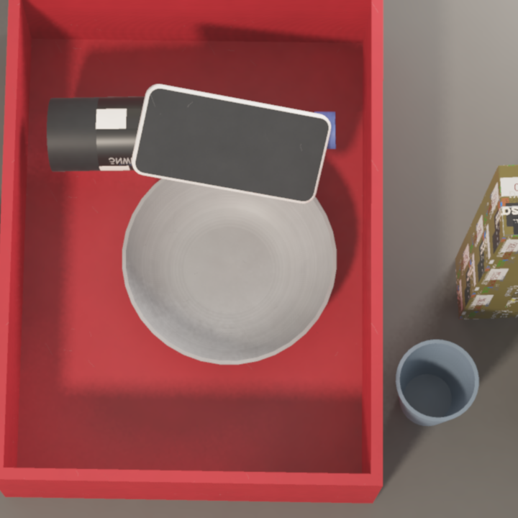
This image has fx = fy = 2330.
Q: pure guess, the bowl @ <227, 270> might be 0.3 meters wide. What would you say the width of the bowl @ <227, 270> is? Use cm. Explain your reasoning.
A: Depth ≈ 189.2 cm
Opposite edges: (122, 263), (331, 288)
Apparent size = √((331 − 122)² + (288 − 263)²) = 210 px
Physical size = depth × apparent size ÷ focal length = 189.2 × 210 ÷ 2330 = 17.1 cm
